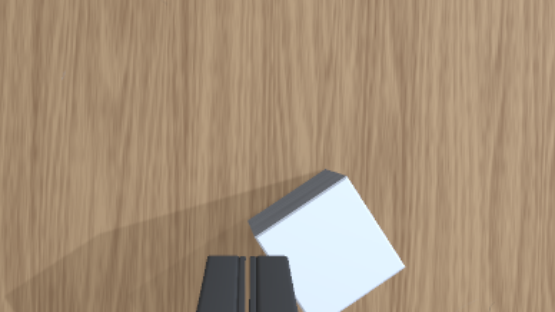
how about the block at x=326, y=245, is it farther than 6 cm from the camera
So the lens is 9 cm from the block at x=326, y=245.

Yes

